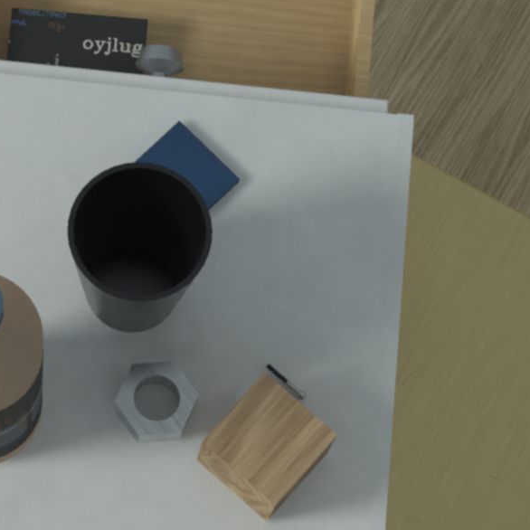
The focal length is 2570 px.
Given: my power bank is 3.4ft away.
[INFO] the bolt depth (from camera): 4.5ft.
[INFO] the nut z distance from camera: 4.4ft.
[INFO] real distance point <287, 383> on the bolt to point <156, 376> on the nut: 0.2ft.
